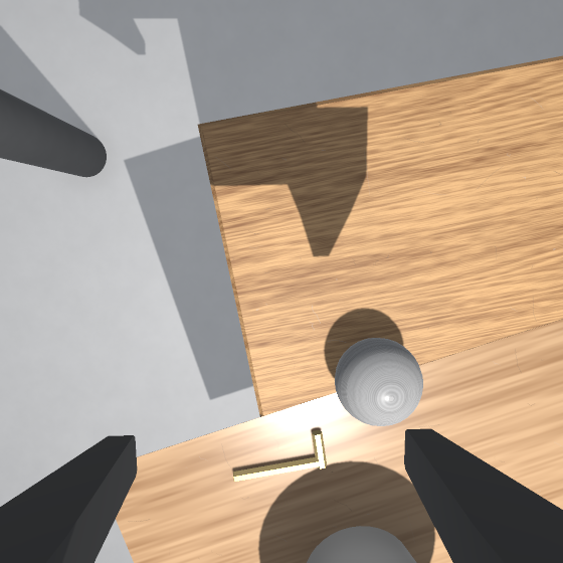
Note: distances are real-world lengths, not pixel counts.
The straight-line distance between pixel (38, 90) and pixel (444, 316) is 989 mm.
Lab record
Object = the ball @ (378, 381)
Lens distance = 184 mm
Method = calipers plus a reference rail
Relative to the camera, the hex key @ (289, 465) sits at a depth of 223 mm.
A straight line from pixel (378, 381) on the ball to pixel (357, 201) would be 84 mm long.
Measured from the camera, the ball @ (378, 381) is 184 mm away.
